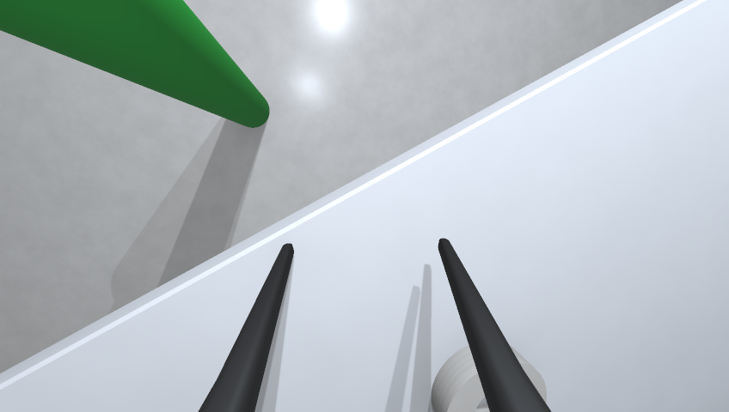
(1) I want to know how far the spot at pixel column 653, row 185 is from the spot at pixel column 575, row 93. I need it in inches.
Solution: 3.6 inches.
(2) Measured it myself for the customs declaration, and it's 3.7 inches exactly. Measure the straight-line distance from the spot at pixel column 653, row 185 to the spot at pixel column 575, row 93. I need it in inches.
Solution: 3.7 inches.
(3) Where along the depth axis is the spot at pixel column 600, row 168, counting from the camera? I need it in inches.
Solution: 6.9 inches.
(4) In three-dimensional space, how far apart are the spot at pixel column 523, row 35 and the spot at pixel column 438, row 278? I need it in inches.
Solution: 38.3 inches.
